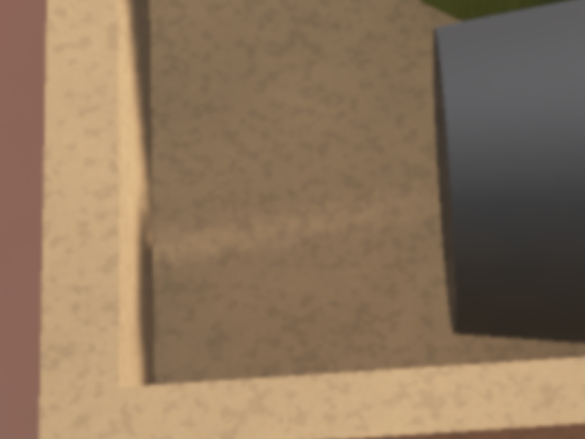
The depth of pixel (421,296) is 0.55 metres.
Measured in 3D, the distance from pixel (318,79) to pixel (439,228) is 0.04 metres.
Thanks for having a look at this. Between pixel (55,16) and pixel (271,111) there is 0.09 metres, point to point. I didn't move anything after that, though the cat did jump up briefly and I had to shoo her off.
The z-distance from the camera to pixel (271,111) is 0.6 metres.
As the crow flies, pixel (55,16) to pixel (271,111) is 0.09 metres.
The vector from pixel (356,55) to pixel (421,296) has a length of 0.06 metres.
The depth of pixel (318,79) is 0.6 metres.
